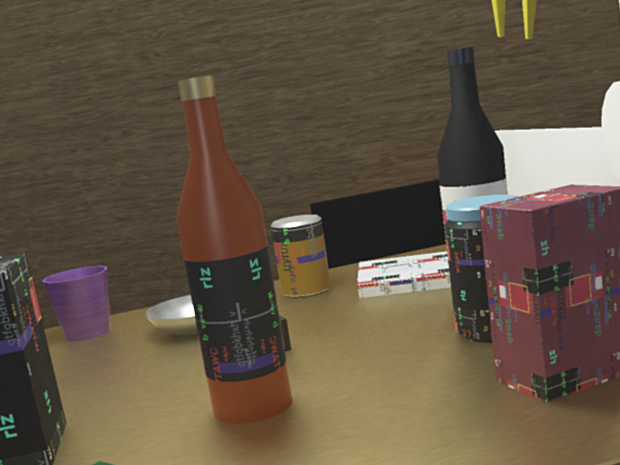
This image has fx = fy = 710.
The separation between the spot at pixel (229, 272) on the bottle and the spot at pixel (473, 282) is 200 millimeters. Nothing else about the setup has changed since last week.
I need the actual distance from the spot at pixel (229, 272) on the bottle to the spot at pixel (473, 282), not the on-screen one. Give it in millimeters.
A straight line from the spot at pixel (229, 272) on the bottle to the spot at pixel (473, 282) would be 200 millimeters long.
